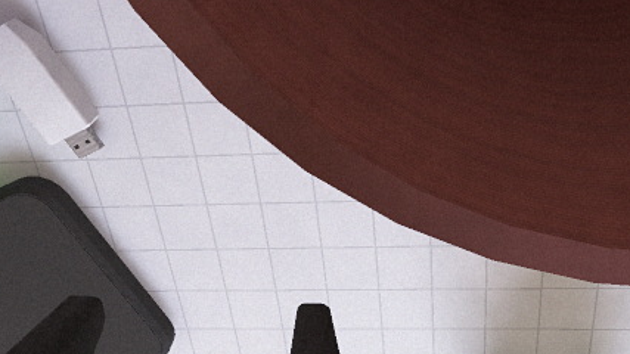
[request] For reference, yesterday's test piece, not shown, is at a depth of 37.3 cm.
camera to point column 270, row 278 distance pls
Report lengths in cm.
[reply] About 19.2 cm from the camera.
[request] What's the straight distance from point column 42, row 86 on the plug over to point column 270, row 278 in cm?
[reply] ~8 cm
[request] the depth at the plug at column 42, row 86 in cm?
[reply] Depth: 16.1 cm.
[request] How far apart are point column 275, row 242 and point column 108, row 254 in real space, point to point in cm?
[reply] Around 4.8 cm.
